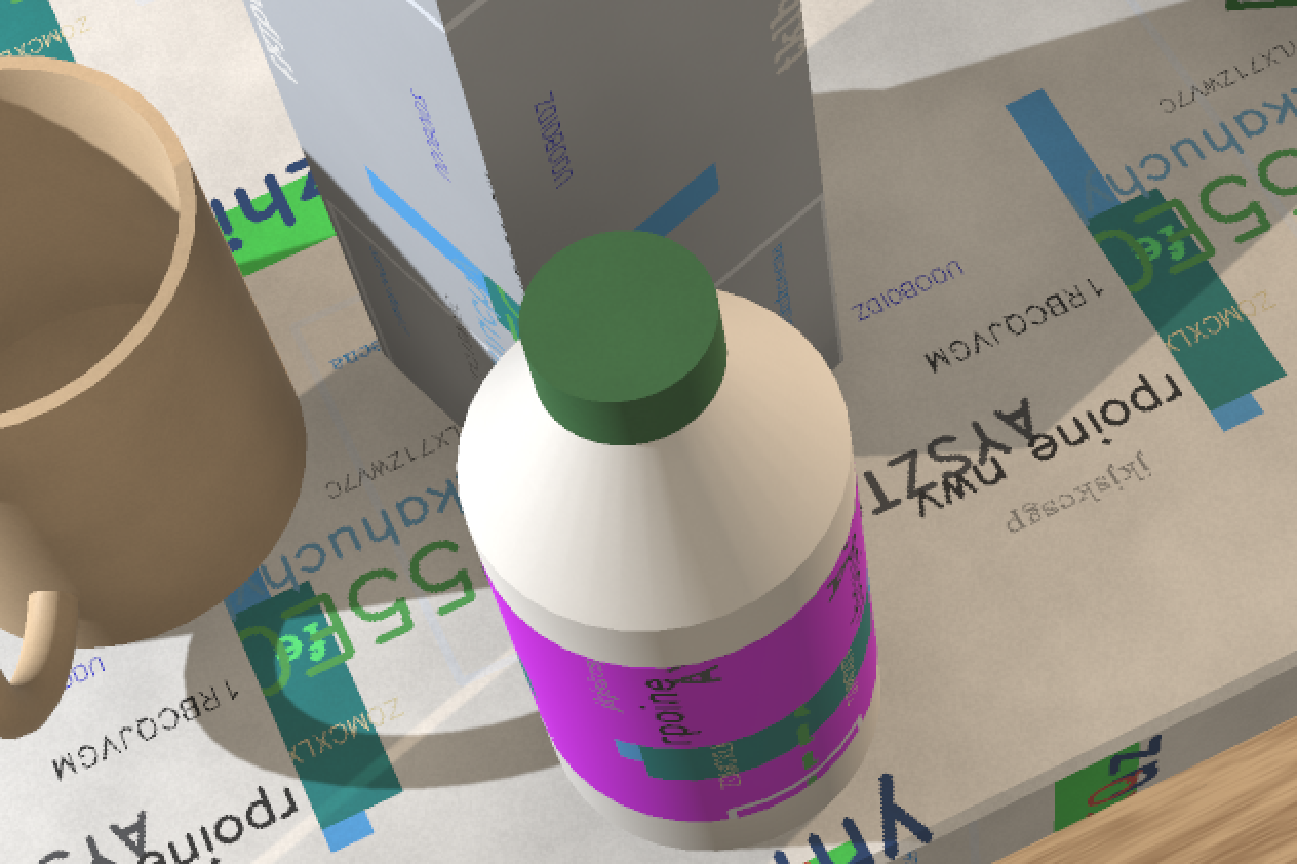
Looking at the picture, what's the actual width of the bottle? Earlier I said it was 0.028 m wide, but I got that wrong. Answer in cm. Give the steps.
Distance ≈ 44.8 cm
Edges: (483, 566), (861, 514)
Size in the image = √((861 - 483)² + (566 - 514)²) = 382 px
Focal length ≈ 2790 px
True size = distance × size in the image / focal length = 44.8 × 382 / 2790 = 6.1 cm
